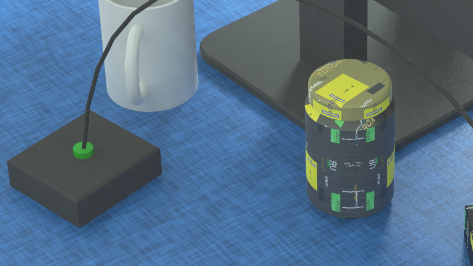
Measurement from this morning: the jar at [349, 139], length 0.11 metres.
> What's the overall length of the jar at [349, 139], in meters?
0.11 metres.
